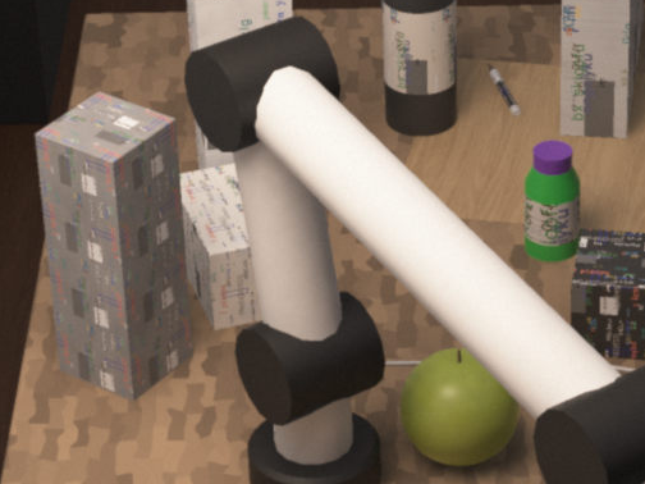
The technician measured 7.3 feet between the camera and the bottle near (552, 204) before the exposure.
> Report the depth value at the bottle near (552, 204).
That's given as 7.3 feet.
